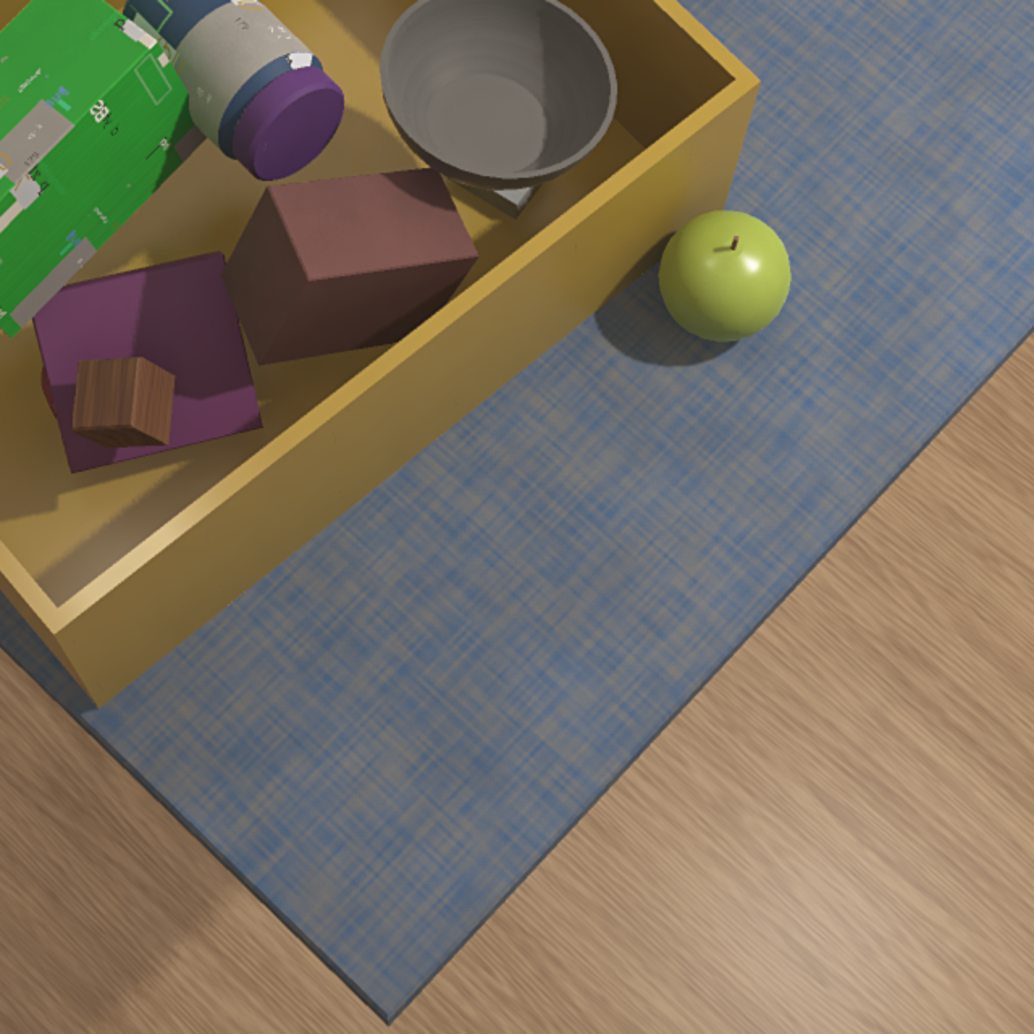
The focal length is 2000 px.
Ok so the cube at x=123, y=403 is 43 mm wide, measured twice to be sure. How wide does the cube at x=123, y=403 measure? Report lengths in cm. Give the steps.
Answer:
True size = 4.3 cm, as given
No estimate is needed, so the answer is 4.3 cm.
